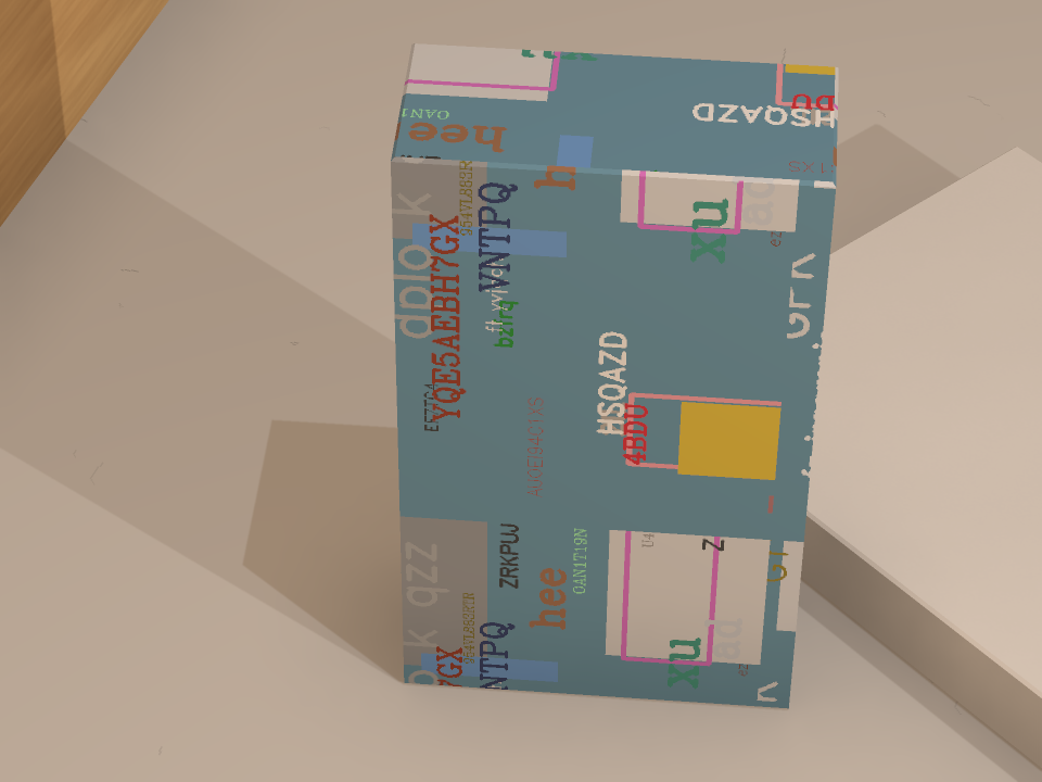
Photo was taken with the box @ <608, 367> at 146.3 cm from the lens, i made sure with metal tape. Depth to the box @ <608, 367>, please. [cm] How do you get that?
Depth = 146.3 cm (your figure)
No estimate is needed, so the answer is 146.3 cm.
